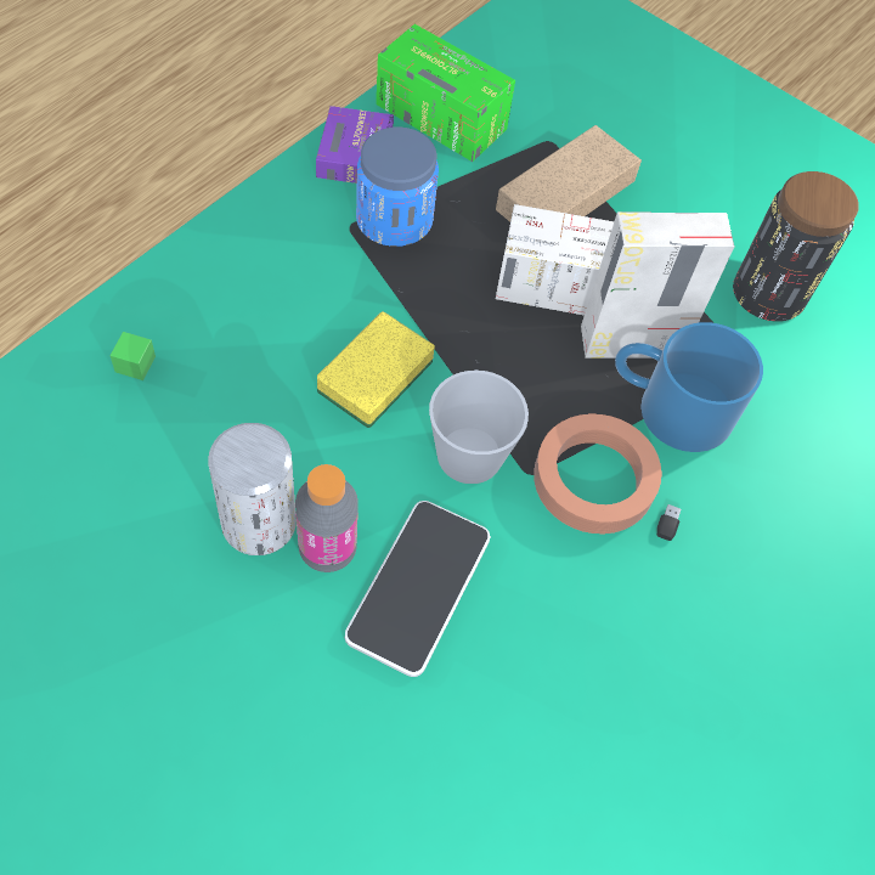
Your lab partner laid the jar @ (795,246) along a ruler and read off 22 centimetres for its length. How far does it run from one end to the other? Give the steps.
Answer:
Physical size ≈ 22.0 cm (from the question)
There's nothing to calculate: the length is 22.0 cm.
